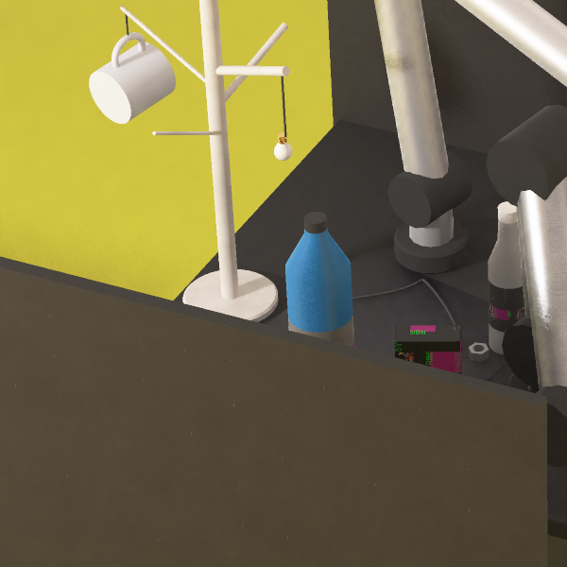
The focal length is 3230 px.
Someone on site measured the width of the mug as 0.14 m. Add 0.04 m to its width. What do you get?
0.18 m.
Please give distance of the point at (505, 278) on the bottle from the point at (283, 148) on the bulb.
~0.43 m.
